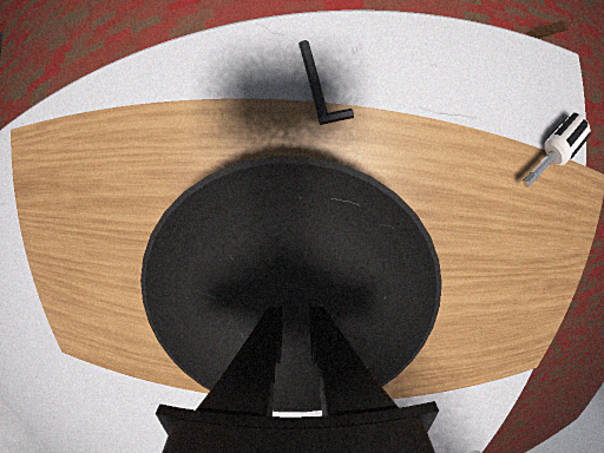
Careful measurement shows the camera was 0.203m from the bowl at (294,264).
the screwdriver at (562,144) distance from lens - 0.153m
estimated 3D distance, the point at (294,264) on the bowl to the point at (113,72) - 0.212m
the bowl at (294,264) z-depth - 0.203m
